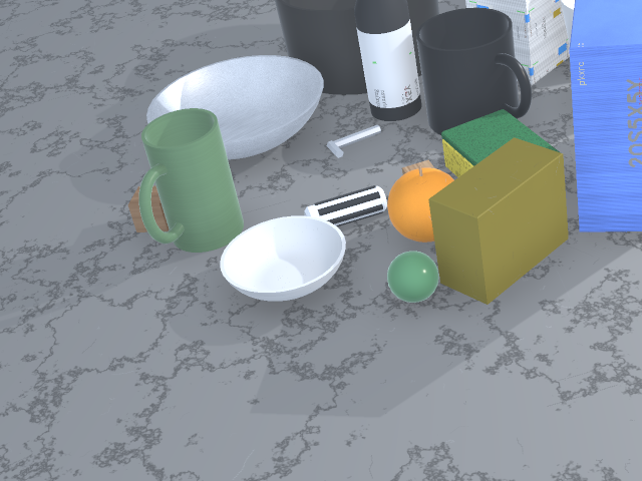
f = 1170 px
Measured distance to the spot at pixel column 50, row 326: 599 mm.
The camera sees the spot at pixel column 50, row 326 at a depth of 599 mm.
